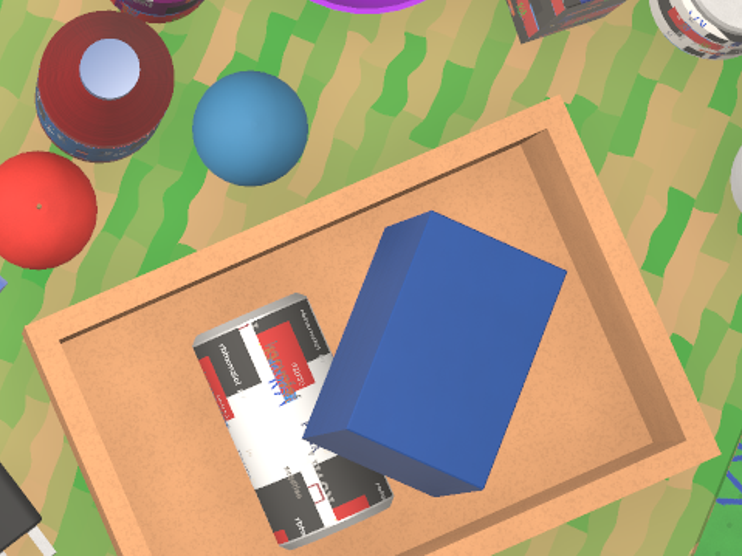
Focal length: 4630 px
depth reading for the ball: 8 feet
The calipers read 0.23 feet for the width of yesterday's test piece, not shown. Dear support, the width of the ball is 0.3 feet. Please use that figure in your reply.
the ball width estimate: 0.3 feet
